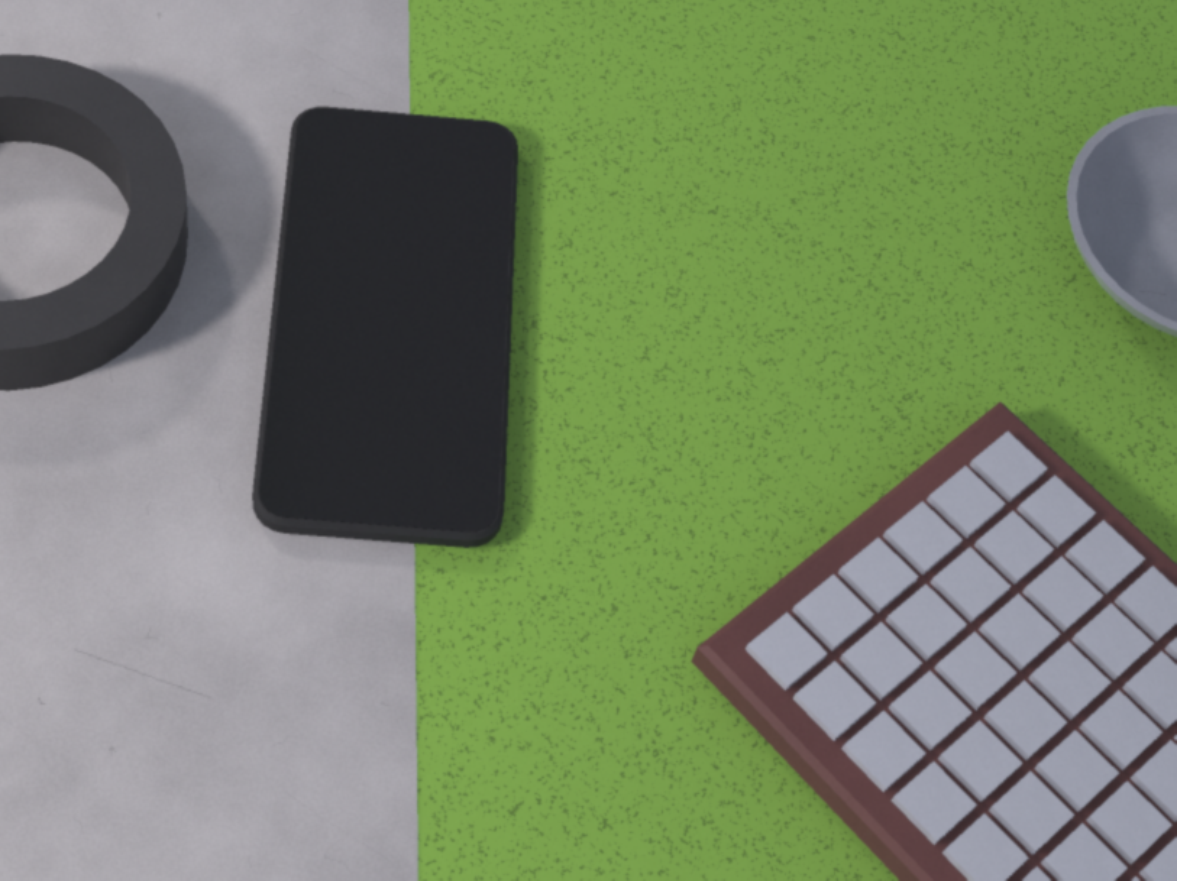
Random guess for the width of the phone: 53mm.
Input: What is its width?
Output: 73mm
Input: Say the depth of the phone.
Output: 682mm
